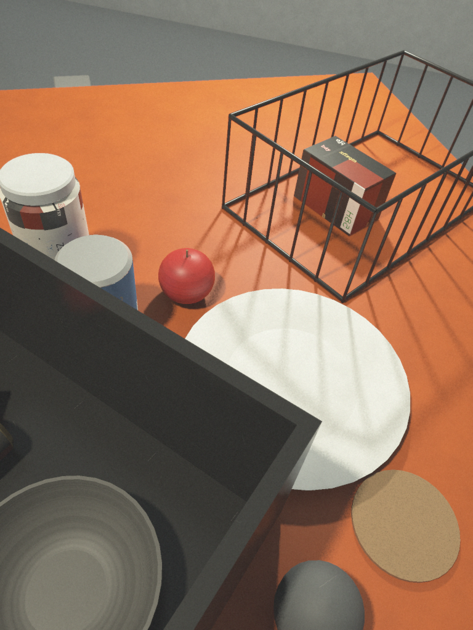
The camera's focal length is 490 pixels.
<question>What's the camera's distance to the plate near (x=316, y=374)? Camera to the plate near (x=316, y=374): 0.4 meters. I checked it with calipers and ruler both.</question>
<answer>0.4 meters</answer>
